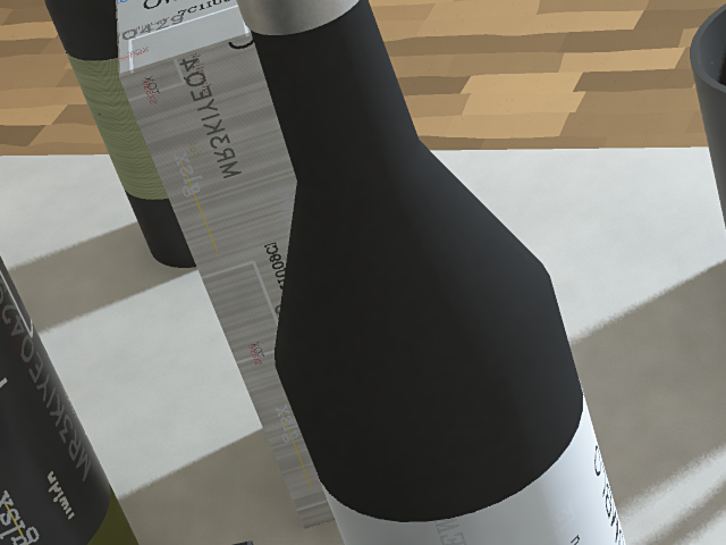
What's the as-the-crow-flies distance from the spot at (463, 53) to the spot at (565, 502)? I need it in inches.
71.6
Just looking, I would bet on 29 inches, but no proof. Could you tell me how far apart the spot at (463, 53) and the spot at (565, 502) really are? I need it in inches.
71.6
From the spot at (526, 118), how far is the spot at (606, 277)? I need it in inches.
53.2
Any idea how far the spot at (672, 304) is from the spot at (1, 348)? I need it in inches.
11
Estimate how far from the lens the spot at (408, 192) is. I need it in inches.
18.5
